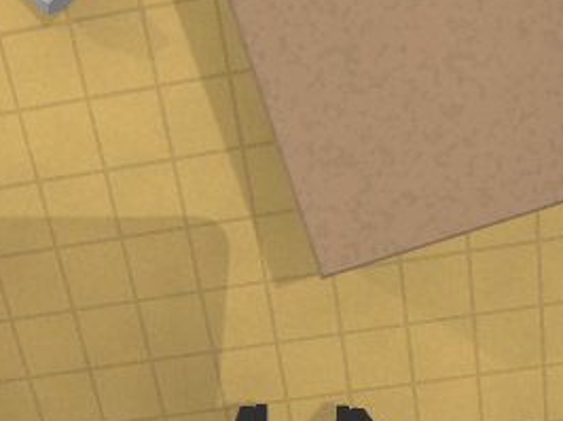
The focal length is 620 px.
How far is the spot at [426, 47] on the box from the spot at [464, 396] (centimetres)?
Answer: 7.2 centimeters
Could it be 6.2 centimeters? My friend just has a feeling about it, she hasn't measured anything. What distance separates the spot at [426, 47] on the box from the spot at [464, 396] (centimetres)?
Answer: 7.2 centimeters
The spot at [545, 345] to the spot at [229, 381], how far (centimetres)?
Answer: 6.4 centimeters
